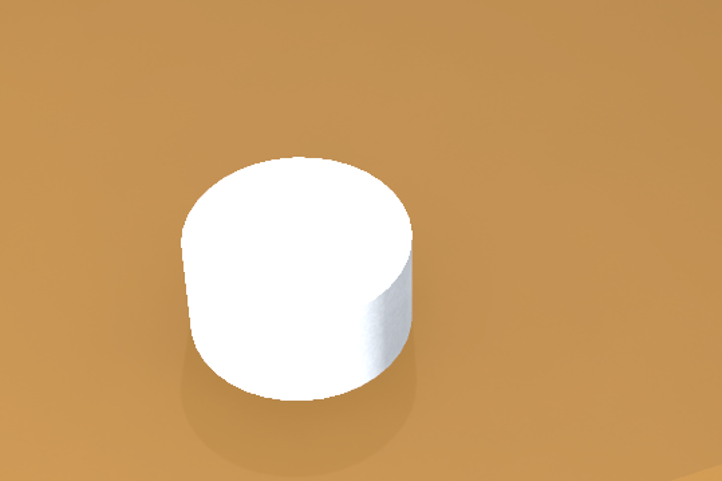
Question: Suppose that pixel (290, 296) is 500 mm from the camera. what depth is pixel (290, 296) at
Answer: 500 mm

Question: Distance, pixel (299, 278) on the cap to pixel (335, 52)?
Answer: Approx. 122 mm

